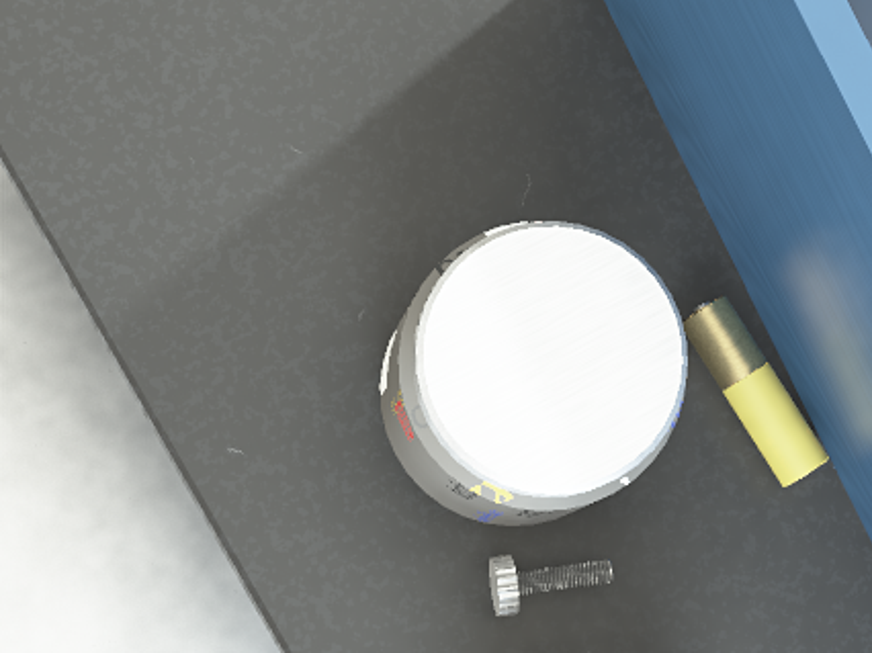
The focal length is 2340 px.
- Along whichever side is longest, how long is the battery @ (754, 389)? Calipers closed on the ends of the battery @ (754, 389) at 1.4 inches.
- 1.4 inches
